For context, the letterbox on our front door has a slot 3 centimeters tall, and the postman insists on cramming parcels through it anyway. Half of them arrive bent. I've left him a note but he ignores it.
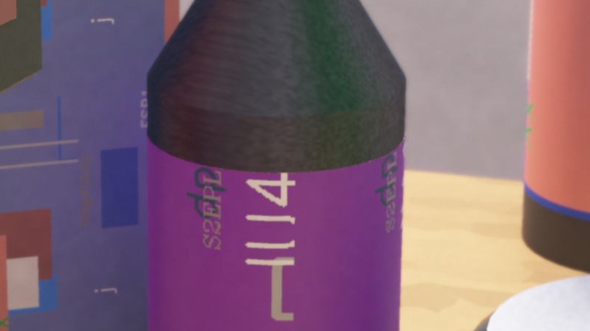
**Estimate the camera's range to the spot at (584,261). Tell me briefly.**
Roughly 66.1 centimeters.

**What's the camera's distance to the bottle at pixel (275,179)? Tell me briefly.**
I'd say 51.1 centimeters.

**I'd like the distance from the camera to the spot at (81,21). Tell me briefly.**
I'd say 55.9 centimeters.

